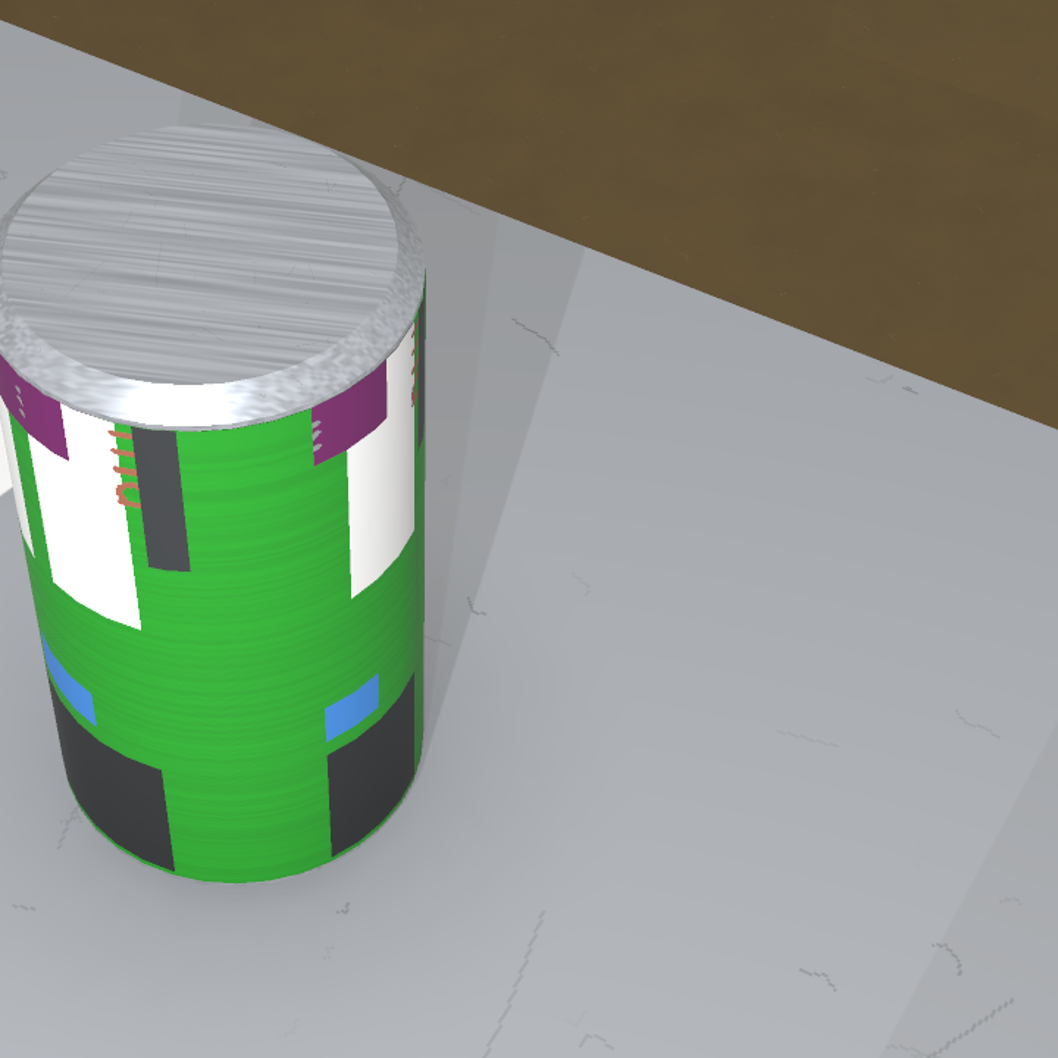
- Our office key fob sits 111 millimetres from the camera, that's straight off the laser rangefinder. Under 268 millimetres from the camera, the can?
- Nope
